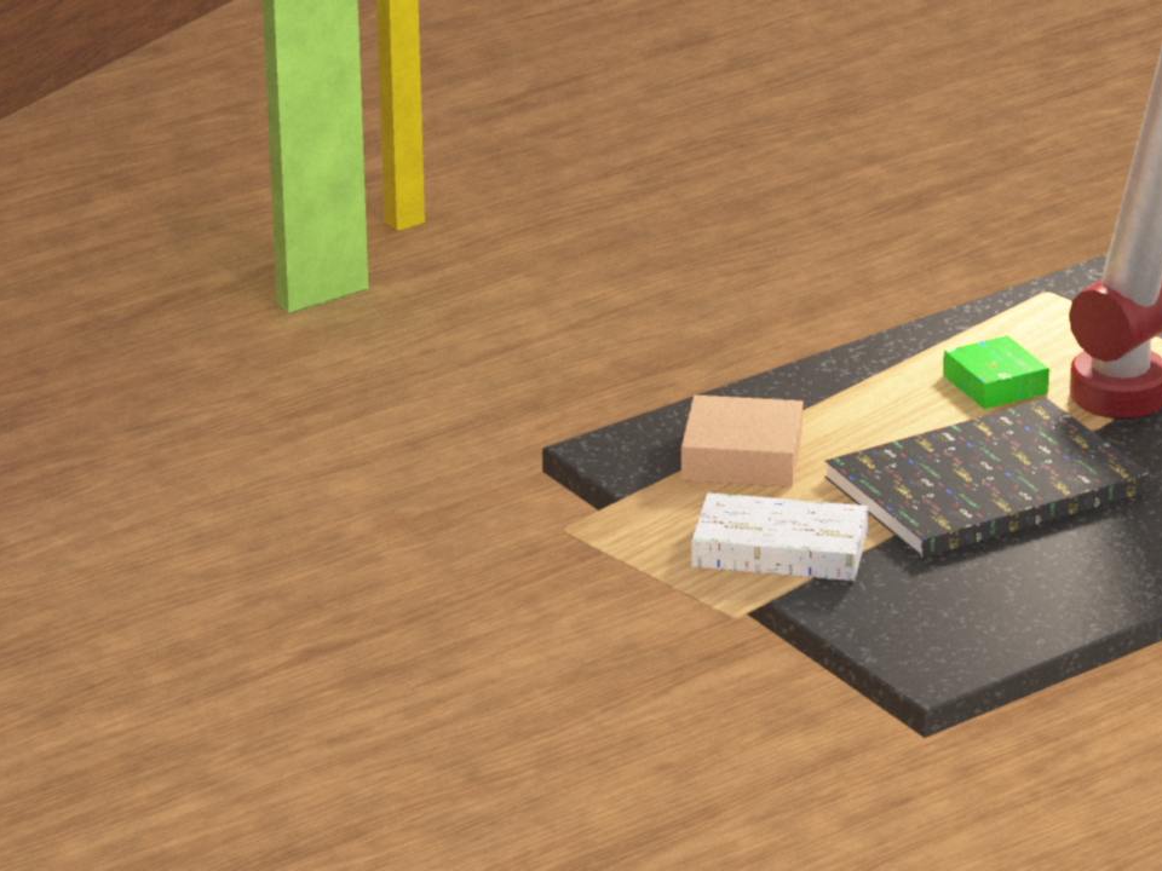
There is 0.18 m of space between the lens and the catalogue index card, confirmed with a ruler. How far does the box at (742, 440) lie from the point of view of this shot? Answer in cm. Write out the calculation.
Real size ≈ 10.3 cm
Edges: (684, 437), (799, 444)
Size in pixels = √((799 − 684)² + (444 − 437)²) = 115 px
Focal length ≈ 4290 px
Distance = focal length × real size / size in pixels = 4290 × 10.3 / 115 = 384.2 cm
